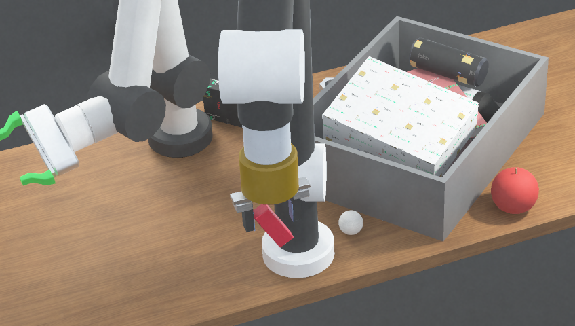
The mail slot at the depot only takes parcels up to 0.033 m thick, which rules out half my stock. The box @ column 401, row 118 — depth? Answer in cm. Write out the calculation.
True size ≈ 22.3 cm
Opposite edges: (339, 94), (462, 146)
Size in pixels = √((462 − 339)² + (146 − 94)²) = 134 px
Focal length ≈ 1400 px
Distance = focal length × true size / size in pixels = 1400 × 22.3 / 134 = 233.0 cm
